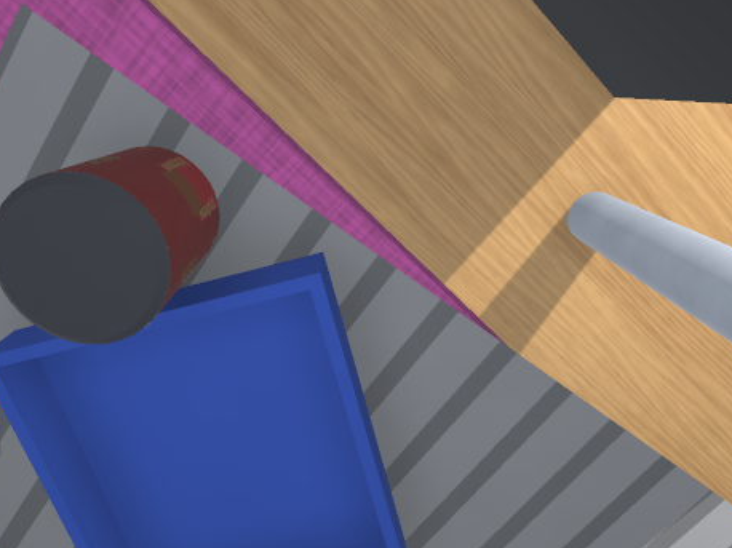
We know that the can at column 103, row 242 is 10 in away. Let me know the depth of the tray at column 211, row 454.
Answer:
16.5 in.
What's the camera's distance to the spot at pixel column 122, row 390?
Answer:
15.8 in.
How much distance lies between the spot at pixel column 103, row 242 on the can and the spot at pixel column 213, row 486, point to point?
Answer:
9.5 in.
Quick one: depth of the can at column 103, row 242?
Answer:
10 in.
